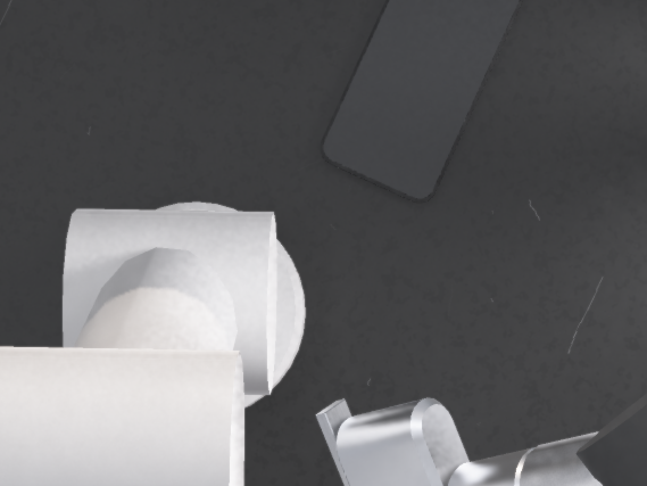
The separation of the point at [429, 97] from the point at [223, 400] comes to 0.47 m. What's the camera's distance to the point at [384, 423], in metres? Depth: 1.149 m.
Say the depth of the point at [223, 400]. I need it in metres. It's 0.998 m away.
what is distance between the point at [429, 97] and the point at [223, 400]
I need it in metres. I get 0.47 m.
